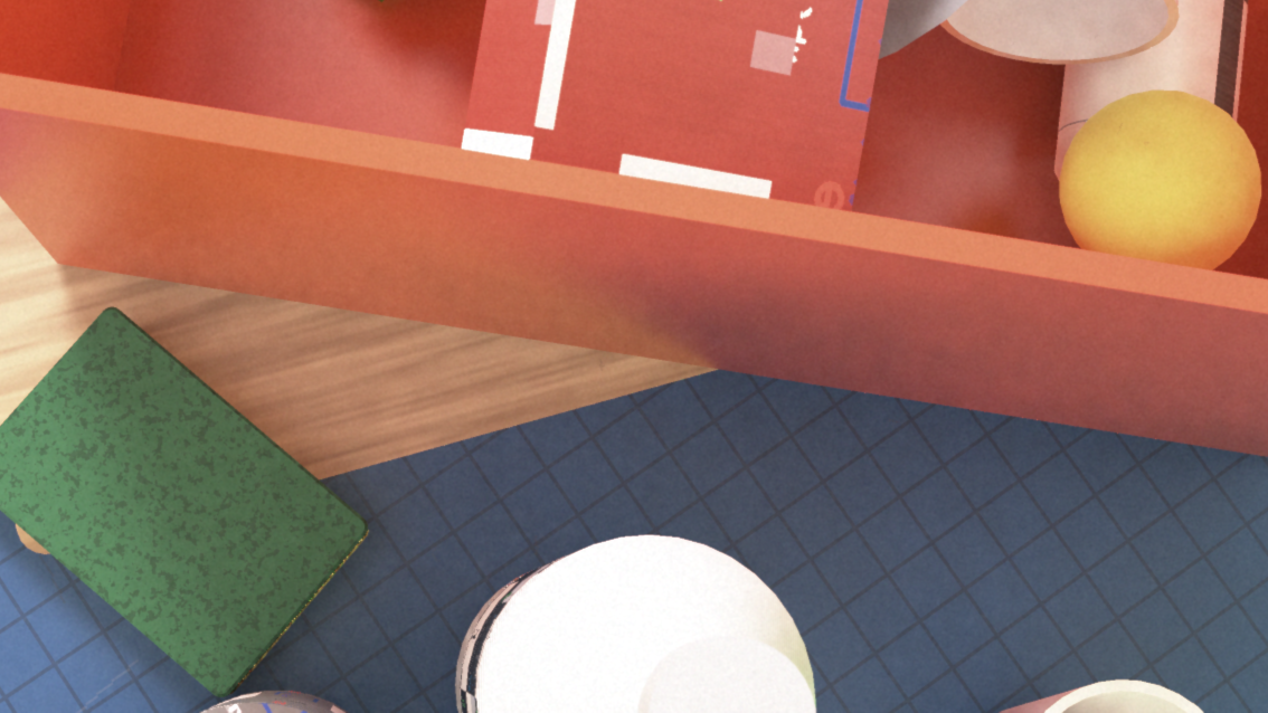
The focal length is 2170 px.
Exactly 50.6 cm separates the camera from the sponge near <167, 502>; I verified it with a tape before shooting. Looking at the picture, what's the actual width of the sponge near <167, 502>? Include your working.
Distance from the camera ≈ 50.6 cm (from the question)
Endpoints: (91, 588), (240, 414)
Span in pixels = √((240 - 91)² + (588 - 414)²) = 229 px
Actual span = distance from the camera · span in pixels / focal length = 50.6 · 229 / 2170 = 5.3 cm
